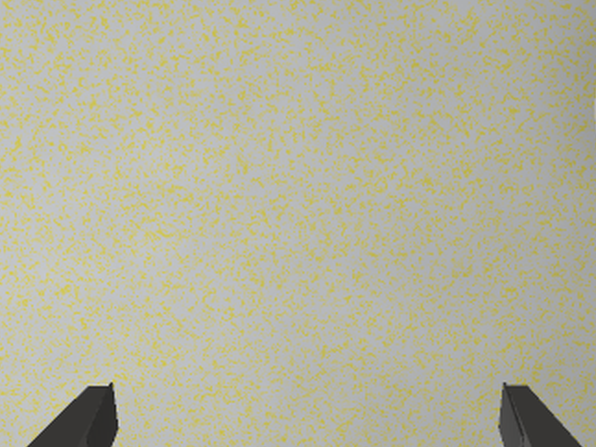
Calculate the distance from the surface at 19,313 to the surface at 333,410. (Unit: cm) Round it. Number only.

20

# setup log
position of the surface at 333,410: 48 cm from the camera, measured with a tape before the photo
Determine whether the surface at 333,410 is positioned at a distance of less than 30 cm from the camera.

no

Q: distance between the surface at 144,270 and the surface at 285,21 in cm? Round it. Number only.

16

